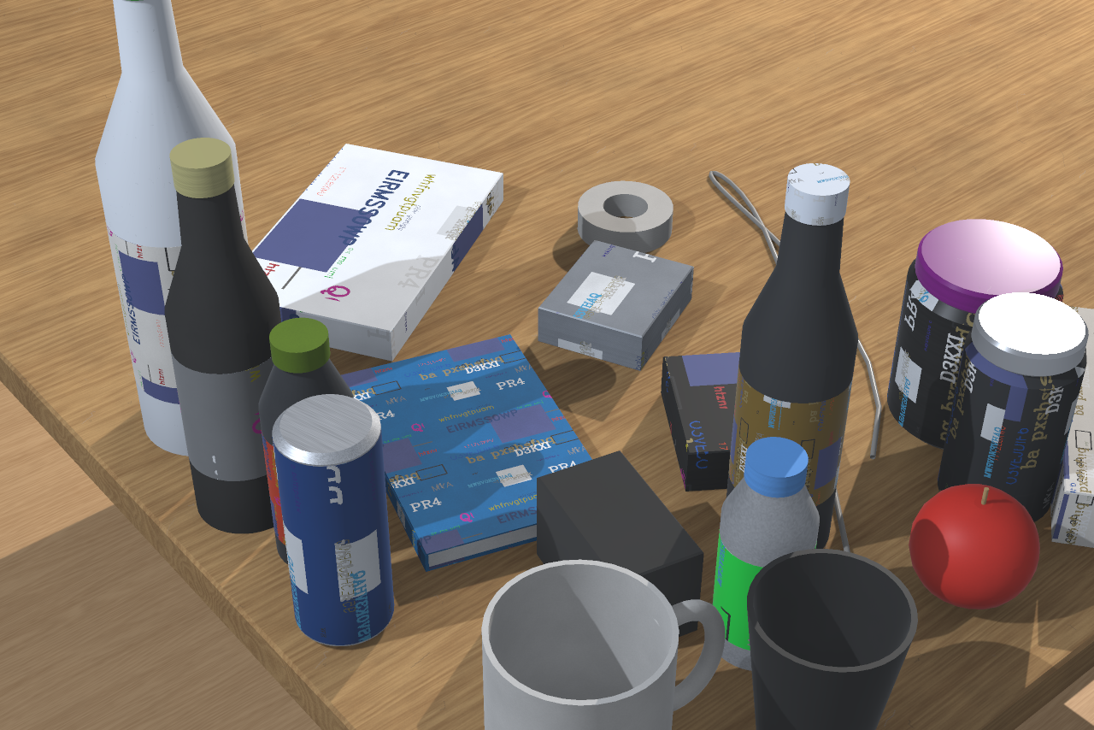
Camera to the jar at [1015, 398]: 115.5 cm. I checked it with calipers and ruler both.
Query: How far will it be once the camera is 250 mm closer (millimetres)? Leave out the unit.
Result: 905
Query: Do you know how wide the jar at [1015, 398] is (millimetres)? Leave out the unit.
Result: 83
